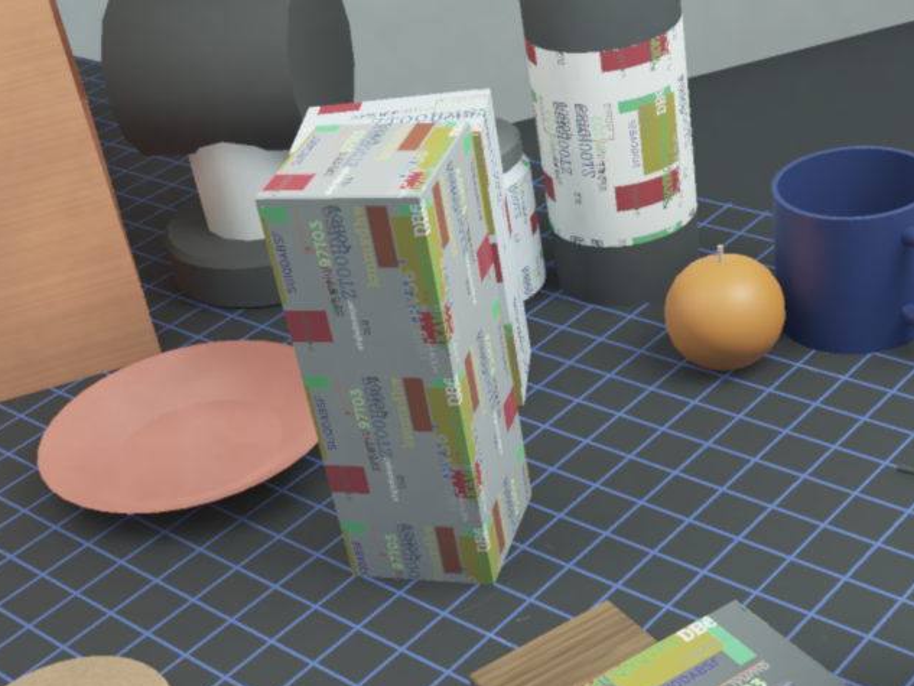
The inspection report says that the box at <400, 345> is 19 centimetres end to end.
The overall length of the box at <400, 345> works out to 19 centimetres.
